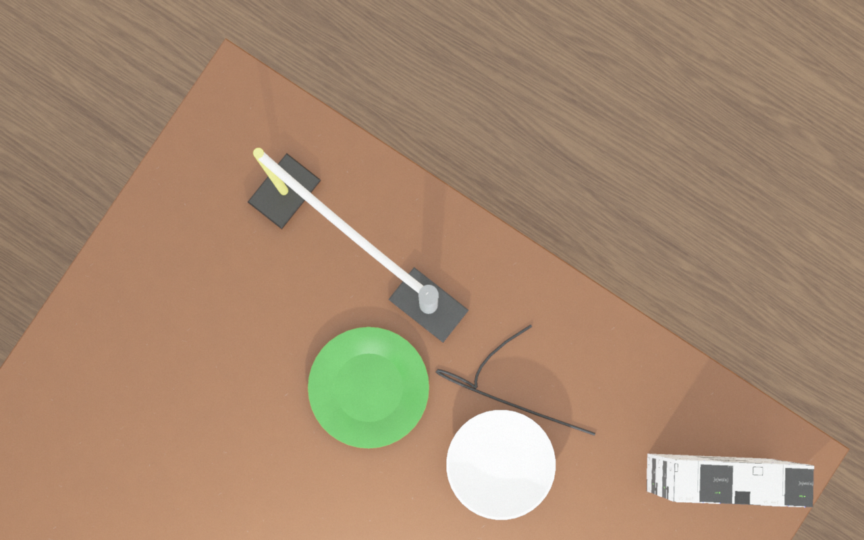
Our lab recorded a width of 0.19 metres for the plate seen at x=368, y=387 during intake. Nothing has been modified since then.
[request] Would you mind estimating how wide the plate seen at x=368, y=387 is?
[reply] 0.19 metres.
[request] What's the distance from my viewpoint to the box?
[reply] 2.36 metres.
